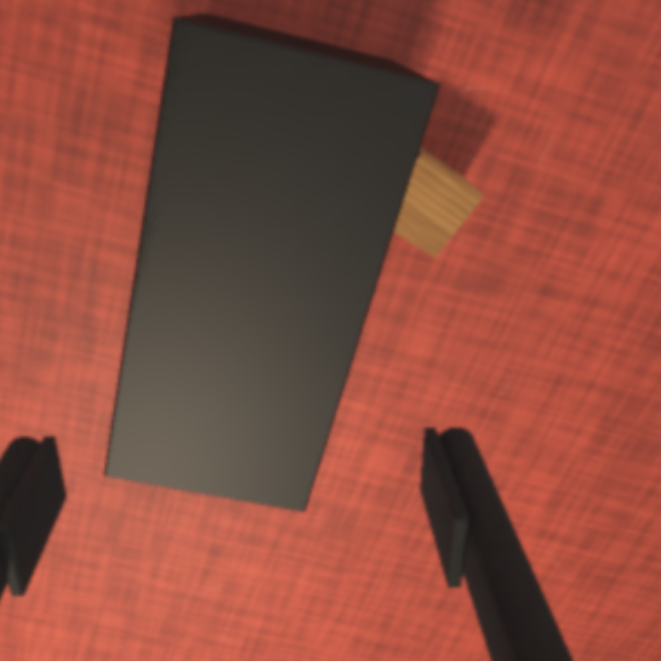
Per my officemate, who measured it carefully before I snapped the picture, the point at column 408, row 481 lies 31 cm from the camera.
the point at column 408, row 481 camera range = 31 cm
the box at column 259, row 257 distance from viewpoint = 17 cm
